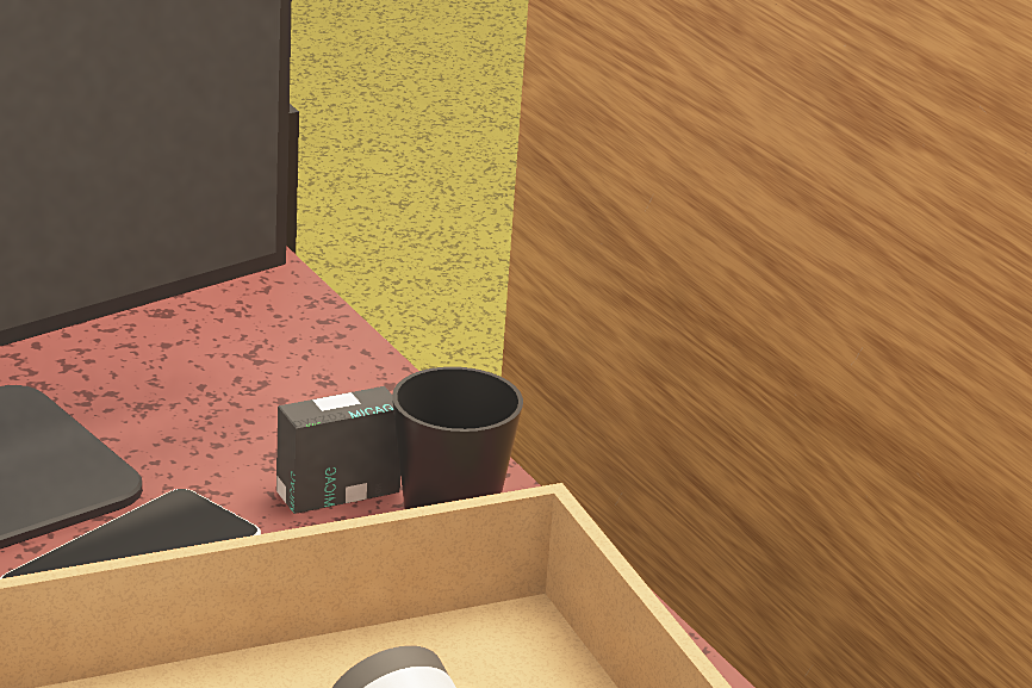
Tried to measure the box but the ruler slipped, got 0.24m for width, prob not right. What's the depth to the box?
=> That's 1.67m.
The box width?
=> roughly 0.08m
